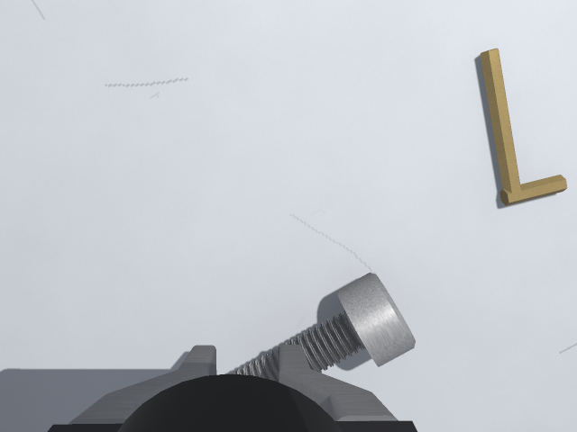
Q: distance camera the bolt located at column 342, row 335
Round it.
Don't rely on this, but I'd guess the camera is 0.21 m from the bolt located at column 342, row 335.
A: 0.16 m.
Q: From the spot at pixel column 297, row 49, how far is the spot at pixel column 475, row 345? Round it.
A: 0.14 m.
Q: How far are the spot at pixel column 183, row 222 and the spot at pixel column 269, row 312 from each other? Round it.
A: 0.05 m.
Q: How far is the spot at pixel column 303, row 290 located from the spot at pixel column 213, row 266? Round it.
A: 0.04 m.
